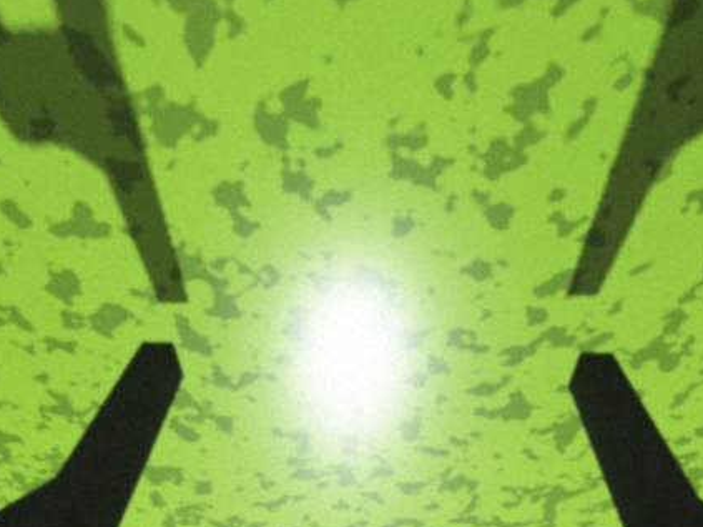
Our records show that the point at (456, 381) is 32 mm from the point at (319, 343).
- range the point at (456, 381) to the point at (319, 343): 32 mm
